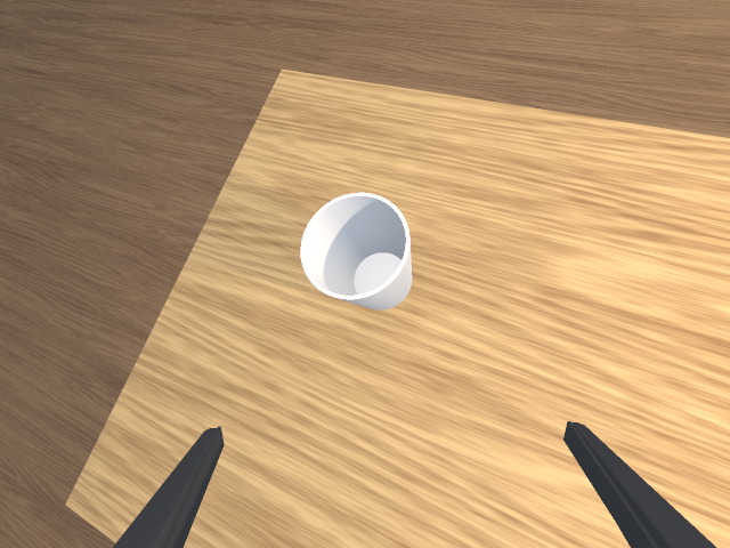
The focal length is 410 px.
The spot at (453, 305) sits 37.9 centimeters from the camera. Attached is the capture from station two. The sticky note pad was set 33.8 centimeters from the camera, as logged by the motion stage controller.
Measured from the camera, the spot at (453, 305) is 37.9 centimeters away.
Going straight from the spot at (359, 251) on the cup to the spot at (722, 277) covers 30.4 centimeters.
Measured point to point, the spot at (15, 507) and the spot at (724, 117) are 211.8 centimeters apart.
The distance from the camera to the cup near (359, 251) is 39.7 centimeters.
